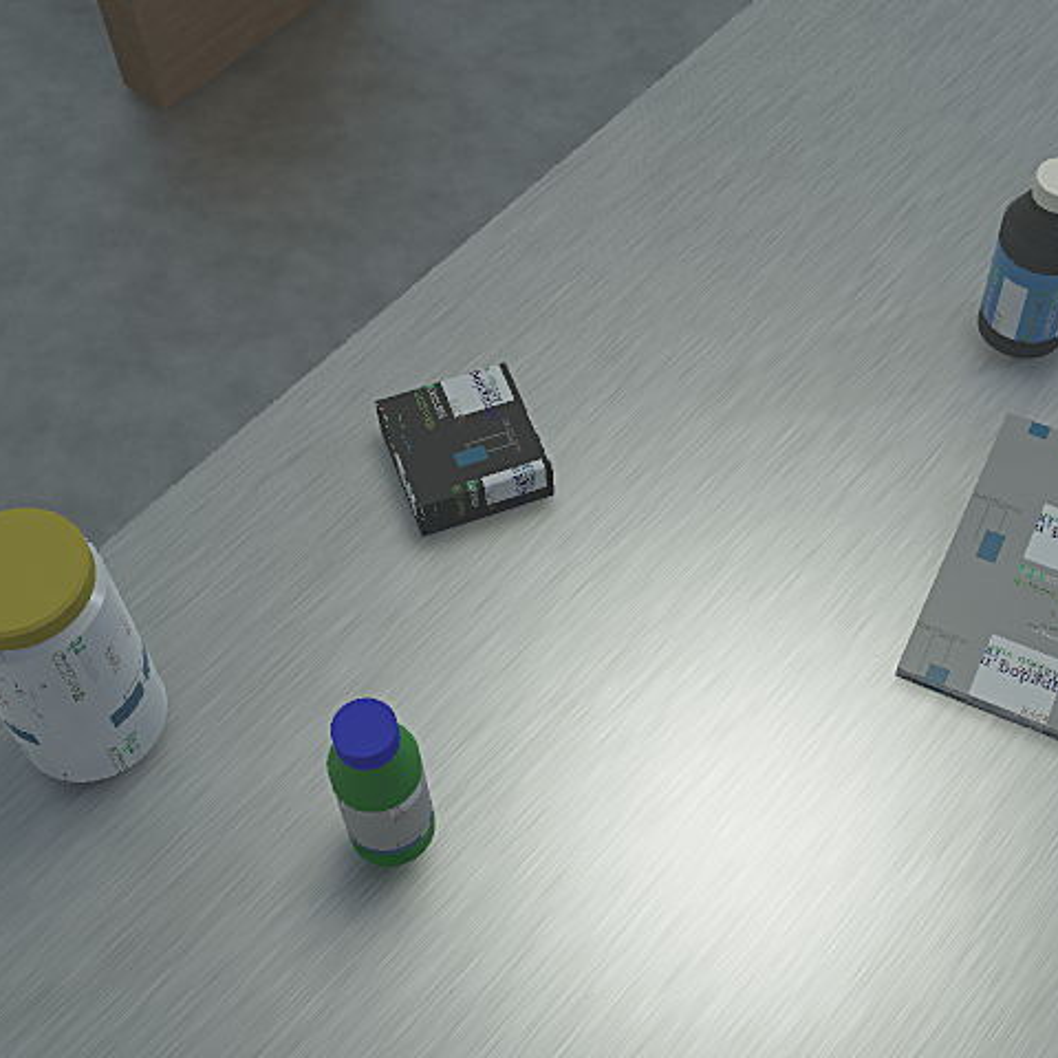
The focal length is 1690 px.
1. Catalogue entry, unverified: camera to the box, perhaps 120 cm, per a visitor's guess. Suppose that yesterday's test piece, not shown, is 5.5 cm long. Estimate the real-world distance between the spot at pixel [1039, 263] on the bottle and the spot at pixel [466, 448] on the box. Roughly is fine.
34 cm.
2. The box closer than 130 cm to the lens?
Yes.
